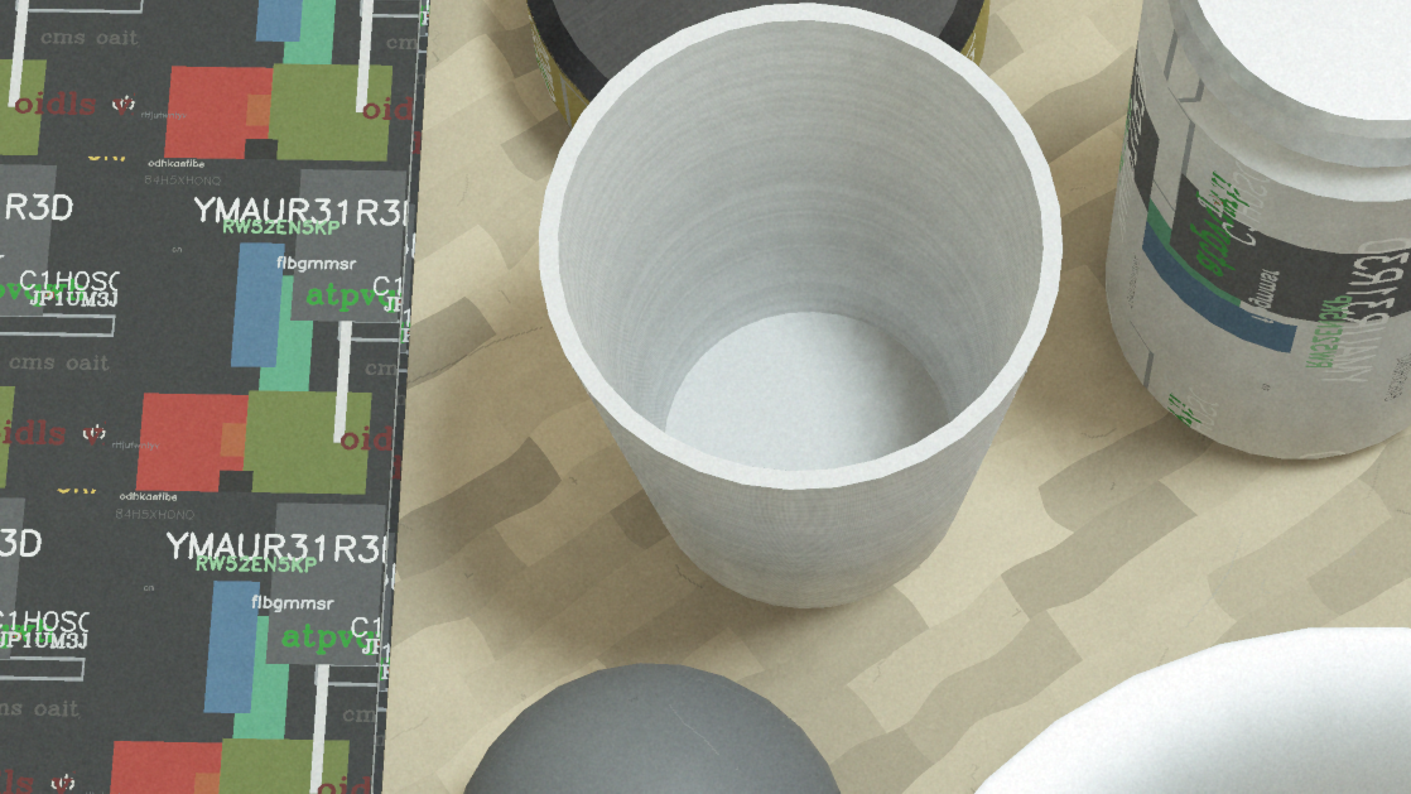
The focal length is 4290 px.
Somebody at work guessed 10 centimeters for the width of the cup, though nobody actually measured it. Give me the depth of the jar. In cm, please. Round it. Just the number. 63
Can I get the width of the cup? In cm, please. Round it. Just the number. 8
